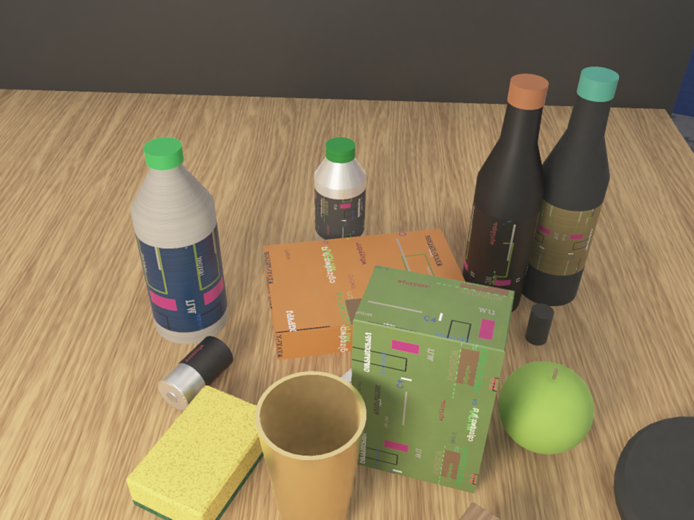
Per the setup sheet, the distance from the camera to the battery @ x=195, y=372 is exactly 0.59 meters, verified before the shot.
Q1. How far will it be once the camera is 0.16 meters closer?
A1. 0.43 meters.

